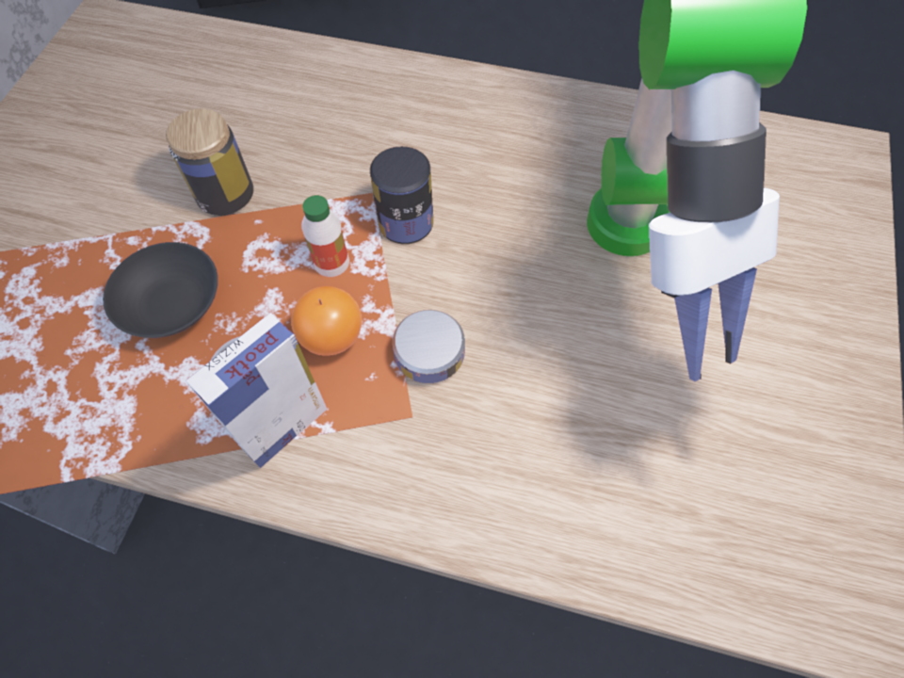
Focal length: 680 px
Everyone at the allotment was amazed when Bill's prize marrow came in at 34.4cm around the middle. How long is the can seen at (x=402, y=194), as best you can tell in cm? 12.4cm
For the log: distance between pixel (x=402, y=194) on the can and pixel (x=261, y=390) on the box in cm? 29.8cm
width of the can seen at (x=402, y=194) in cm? 7cm
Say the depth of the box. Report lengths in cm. 65.2cm
